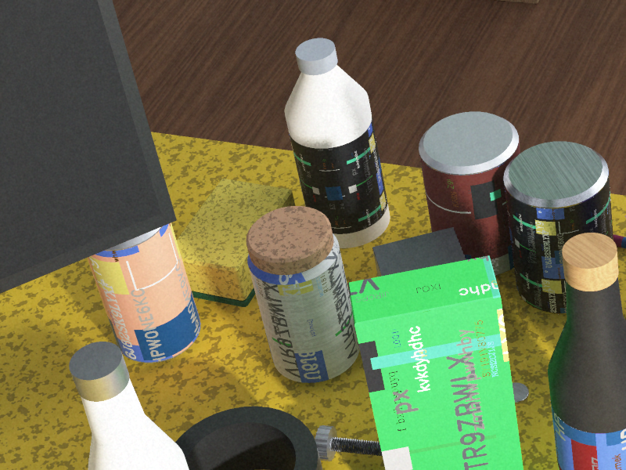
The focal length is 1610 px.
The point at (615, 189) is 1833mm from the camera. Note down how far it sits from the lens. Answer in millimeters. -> 1833mm
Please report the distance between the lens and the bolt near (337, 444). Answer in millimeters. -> approx. 850mm
